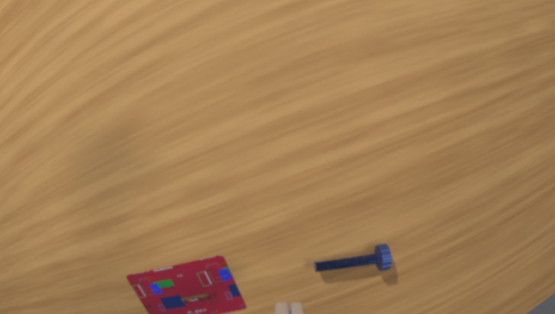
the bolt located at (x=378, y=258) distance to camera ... 19.6 cm
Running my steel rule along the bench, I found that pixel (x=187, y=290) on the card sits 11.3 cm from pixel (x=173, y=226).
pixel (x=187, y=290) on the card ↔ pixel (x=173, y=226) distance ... 11.3 cm
